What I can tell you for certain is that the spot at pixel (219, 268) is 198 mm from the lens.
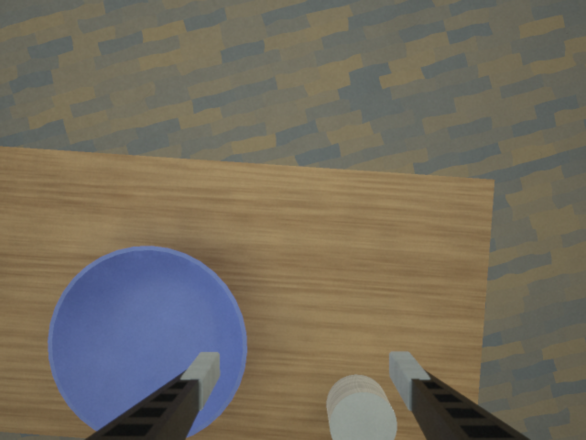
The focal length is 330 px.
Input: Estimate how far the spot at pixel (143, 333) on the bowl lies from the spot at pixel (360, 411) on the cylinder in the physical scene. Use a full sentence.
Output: A straight line from the spot at pixel (360, 411) on the cylinder to the spot at pixel (143, 333) on the bowl would be 130 mm long.
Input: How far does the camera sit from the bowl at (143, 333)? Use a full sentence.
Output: Relative to the camera, the bowl at (143, 333) sits at a depth of 196 mm.
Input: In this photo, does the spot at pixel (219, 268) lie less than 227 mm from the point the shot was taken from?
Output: yep
